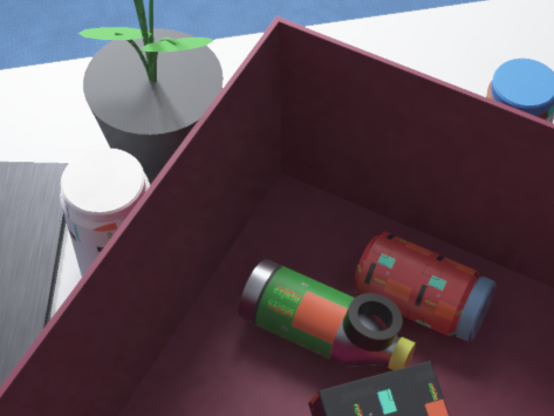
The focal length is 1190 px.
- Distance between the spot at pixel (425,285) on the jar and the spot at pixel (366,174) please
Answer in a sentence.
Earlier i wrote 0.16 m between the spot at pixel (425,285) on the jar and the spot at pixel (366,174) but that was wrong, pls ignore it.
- The direct distance between the spot at pixel (425,285) on the jar and the spot at pixel (366,174) works out to 0.138 m.
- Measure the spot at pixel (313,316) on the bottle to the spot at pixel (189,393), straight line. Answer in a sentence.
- The Euclidean distance from the spot at pixel (313,316) on the bottle to the spot at pixel (189,393) measures 0.132 m.
